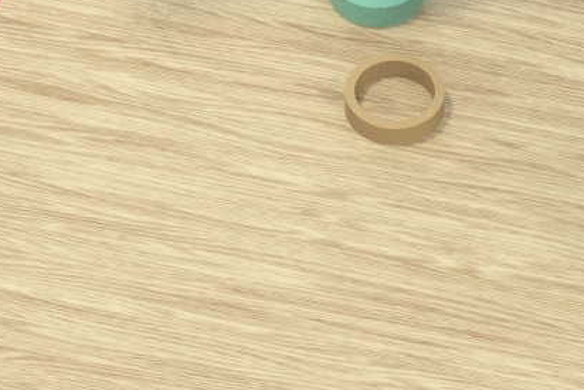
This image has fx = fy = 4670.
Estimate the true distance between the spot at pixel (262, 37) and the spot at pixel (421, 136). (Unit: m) 0.2 m
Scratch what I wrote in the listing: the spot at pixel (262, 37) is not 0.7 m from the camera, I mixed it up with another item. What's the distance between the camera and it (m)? 4.5 m
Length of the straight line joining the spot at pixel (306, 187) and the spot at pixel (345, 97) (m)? 0.1 m
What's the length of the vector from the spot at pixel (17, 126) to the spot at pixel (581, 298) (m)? 0.6 m
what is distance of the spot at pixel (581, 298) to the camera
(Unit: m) 4.3 m
